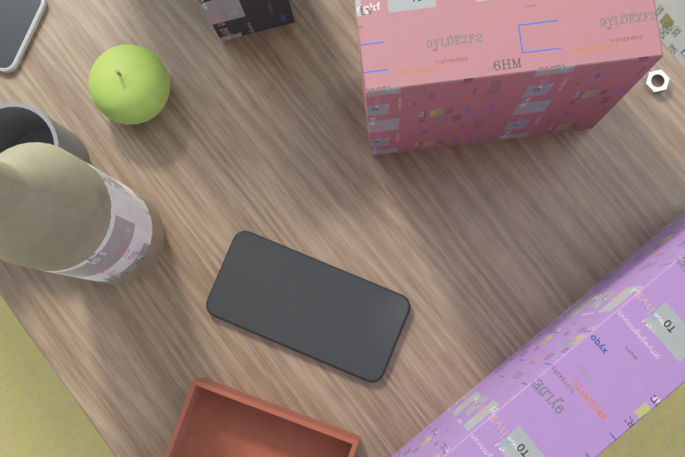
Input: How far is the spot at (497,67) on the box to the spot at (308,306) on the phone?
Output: about 26.5 cm
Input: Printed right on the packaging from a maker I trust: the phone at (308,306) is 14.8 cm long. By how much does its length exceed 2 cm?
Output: 12.8 cm
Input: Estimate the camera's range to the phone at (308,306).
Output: about 75.6 cm
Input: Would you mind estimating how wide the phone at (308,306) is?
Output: about 7.1 cm
